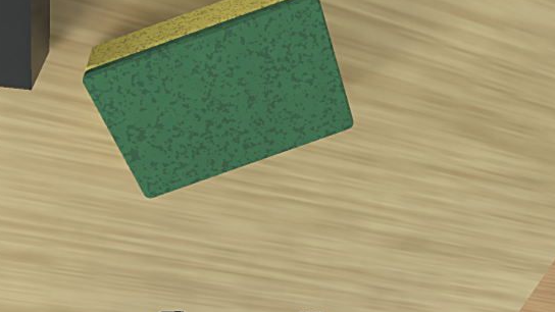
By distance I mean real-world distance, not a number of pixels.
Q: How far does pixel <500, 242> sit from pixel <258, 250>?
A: 0.131 m
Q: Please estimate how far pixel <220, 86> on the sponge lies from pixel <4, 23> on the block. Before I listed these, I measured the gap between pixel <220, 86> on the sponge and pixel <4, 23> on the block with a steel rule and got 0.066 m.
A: 0.066 m
